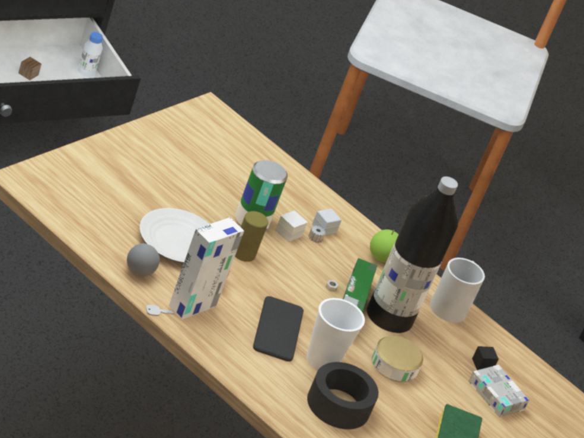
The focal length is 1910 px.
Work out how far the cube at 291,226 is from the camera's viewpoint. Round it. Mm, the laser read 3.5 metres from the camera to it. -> Based on your figure, 3.5 metres.
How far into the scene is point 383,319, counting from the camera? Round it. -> The camera is 3.4 metres from point 383,319.
